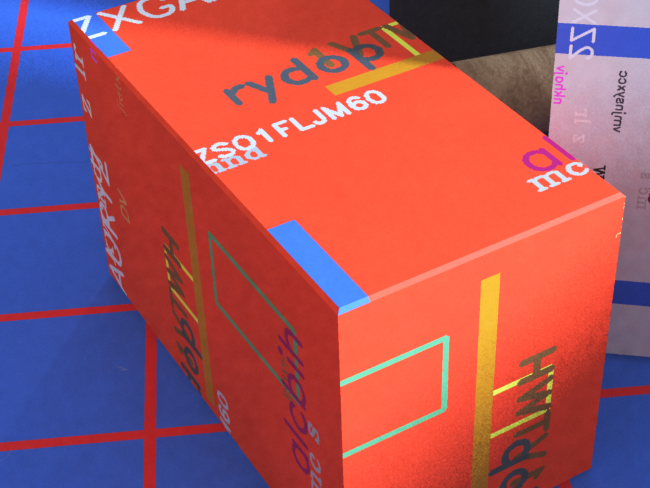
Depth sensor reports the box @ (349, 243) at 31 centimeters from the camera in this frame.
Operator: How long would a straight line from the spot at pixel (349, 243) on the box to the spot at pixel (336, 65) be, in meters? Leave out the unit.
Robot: 0.077
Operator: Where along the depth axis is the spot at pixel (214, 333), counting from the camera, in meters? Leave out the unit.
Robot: 0.374
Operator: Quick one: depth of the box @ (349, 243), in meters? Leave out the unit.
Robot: 0.31
